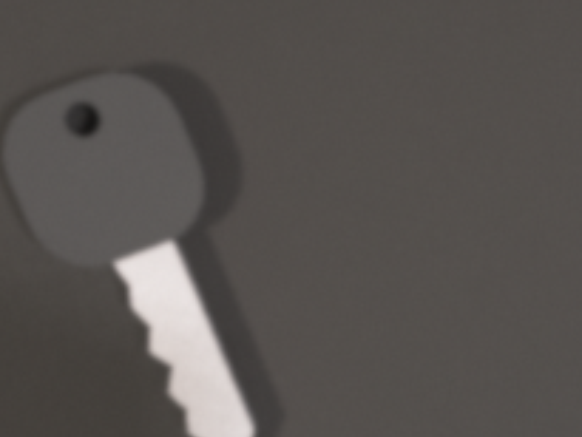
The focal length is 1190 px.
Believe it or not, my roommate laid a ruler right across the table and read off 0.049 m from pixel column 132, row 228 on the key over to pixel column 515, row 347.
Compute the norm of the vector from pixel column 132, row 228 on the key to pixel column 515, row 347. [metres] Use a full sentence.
A straight line from pixel column 132, row 228 on the key to pixel column 515, row 347 would be 0.049 m long.
